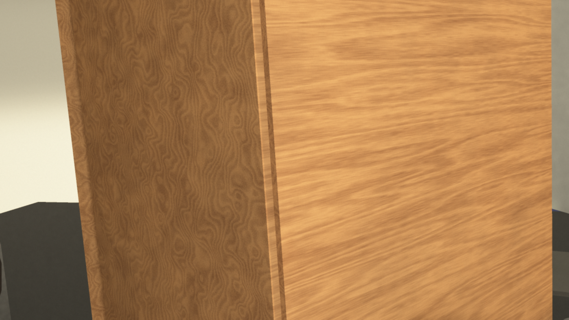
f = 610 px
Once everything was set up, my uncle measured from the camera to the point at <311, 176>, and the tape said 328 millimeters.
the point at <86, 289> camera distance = 3996 millimeters
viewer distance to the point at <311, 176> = 328 millimeters
